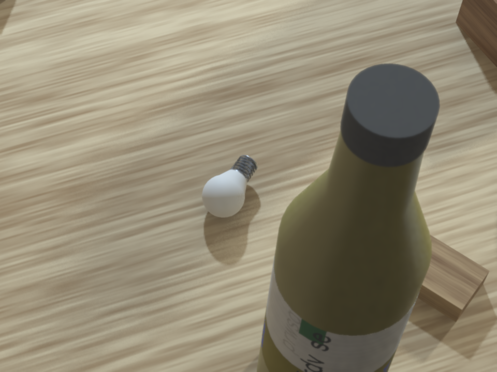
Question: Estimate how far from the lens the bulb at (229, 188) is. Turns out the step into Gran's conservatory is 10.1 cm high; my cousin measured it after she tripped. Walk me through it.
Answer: True size ~ 1.8 cm
Endpoints: (220, 174), (244, 198)
Size in pixels = sqrt((244 - 220)**2 + (198 - 174)**2) = 34 px
Focal length ~ 1170 px
Distance from the camera = focal length * true size / size in pixels = 1170 * 1.8 / 34 = 61.9 cm
